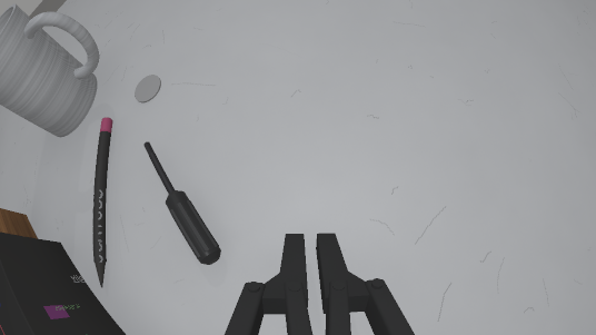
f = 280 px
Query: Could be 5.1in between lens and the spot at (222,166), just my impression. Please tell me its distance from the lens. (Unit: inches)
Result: 6.3in
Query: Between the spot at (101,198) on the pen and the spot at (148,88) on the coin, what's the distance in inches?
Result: 3.4in
